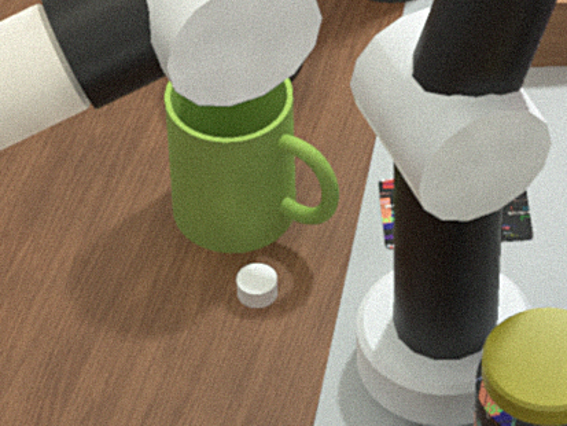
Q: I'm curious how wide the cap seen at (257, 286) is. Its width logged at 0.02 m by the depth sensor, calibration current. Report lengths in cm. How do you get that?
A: Actual size ~ 2.0 cm, as given
So the width is 2.0 cm.
